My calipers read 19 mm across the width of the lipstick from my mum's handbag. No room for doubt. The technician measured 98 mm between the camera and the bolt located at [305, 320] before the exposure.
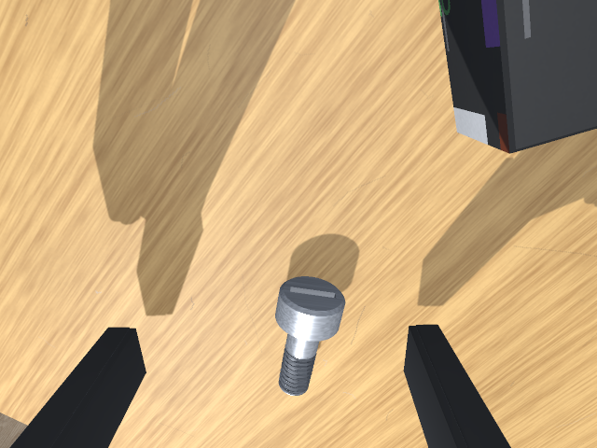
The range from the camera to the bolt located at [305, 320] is 98 mm.
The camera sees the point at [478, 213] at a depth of 107 mm.
